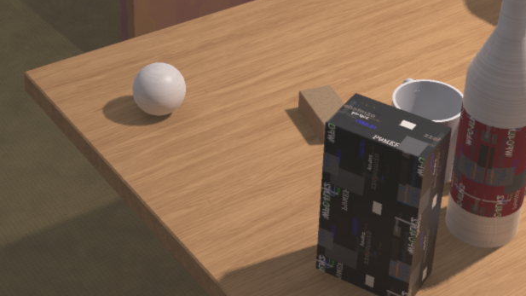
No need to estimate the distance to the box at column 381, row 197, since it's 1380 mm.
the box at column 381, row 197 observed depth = 1380 mm.
